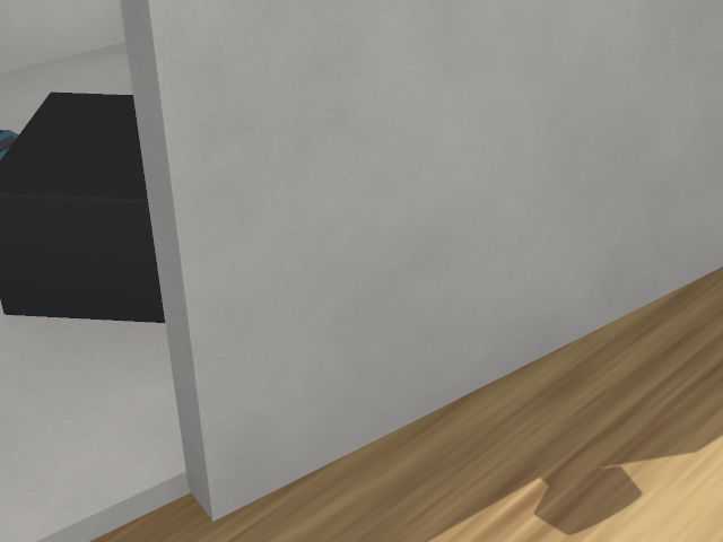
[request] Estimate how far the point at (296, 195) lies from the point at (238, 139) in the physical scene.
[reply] Estimated: 23 mm.
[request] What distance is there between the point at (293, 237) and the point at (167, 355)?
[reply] Somewhere around 96 mm.
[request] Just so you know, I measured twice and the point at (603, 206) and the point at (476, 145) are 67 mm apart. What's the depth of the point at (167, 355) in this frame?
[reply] Depth: 337 mm.
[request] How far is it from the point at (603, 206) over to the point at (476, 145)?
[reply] I get 67 mm.
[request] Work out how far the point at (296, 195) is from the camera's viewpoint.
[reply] 248 mm from the camera.
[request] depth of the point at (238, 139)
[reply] 230 mm from the camera.
